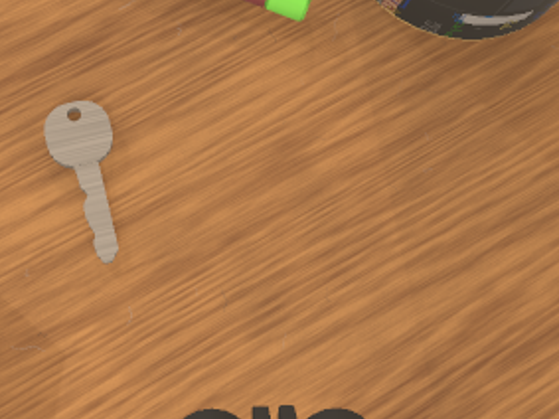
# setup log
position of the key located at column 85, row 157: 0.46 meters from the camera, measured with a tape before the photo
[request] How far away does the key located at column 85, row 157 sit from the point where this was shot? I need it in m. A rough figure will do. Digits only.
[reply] 0.46
